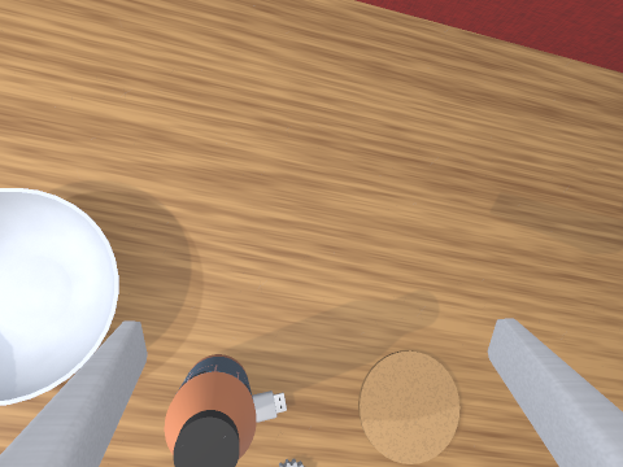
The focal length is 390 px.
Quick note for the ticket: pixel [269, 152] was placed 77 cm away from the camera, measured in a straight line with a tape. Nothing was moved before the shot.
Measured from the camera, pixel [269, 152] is 77 cm away.
